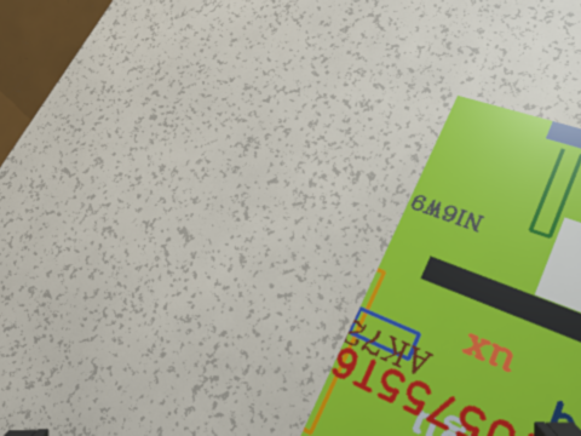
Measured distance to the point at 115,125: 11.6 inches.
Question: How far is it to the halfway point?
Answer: 5.8 inches

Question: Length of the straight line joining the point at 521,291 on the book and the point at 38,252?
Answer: 8.2 inches

